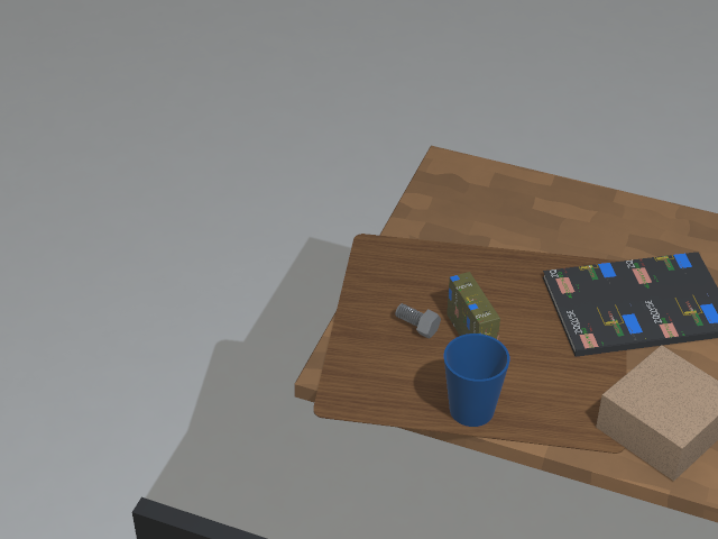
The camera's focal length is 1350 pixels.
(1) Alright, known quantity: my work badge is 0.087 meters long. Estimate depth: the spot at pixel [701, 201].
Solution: 3.08 meters
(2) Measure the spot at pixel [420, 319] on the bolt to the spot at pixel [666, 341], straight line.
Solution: 0.32 meters
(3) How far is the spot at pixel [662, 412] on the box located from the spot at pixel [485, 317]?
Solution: 0.25 meters
